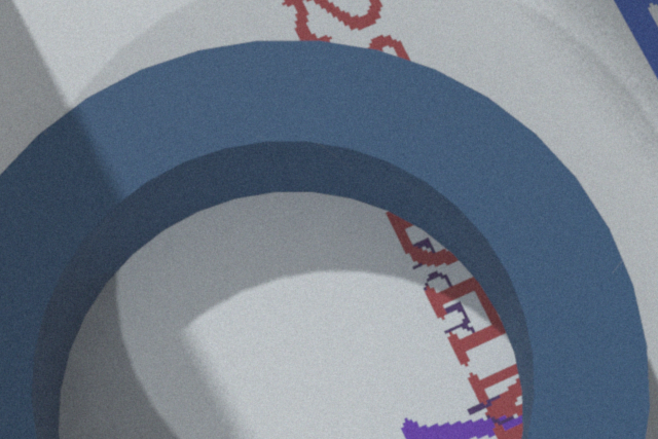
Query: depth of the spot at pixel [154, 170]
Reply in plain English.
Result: The camera is separated from the spot at pixel [154, 170] by 28.8 centimetres.
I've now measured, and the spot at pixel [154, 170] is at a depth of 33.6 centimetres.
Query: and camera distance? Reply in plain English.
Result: The spot at pixel [154, 170] sits 33.6 centimetres from the camera.
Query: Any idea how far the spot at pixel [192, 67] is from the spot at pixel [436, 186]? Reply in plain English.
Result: Straight-line distance, the spot at pixel [192, 67] to the spot at pixel [436, 186]: 5.1 centimetres.
